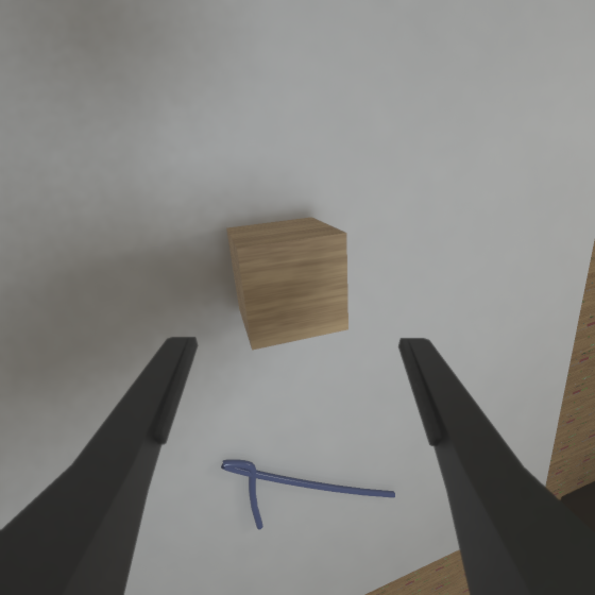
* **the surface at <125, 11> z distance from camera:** 166 mm
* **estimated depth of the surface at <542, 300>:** 322 mm
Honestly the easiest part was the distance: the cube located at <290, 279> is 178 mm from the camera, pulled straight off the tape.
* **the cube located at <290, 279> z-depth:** 178 mm
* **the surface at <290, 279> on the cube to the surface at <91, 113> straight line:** 136 mm
